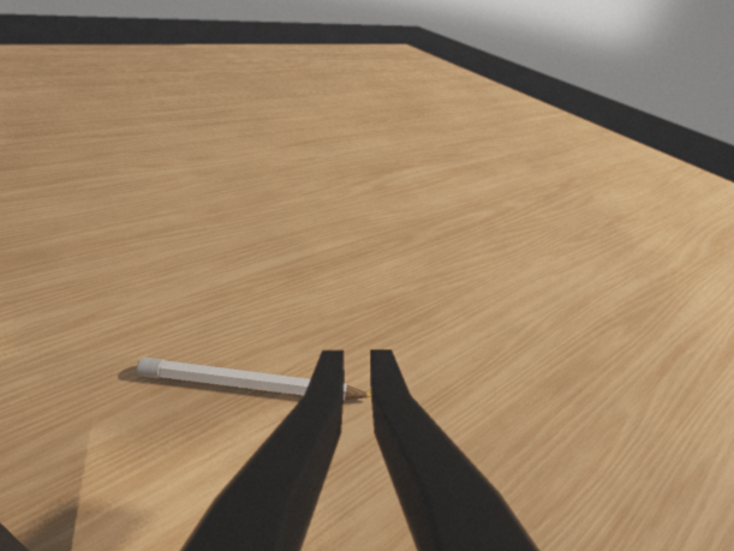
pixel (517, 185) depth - 39.6 centimetres.
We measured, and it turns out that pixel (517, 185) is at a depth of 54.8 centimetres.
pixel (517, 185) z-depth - 54.8 centimetres.
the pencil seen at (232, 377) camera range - 25.3 centimetres.
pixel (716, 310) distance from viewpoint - 40.1 centimetres.
